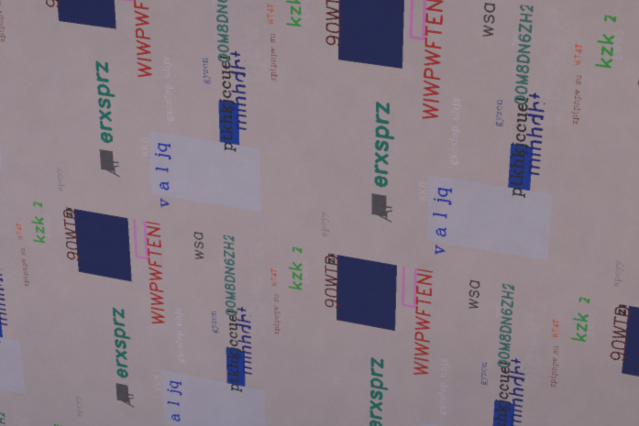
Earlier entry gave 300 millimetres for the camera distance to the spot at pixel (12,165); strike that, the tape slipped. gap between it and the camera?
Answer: ~377 millimetres
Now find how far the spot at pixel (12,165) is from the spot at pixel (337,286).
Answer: ~76 millimetres
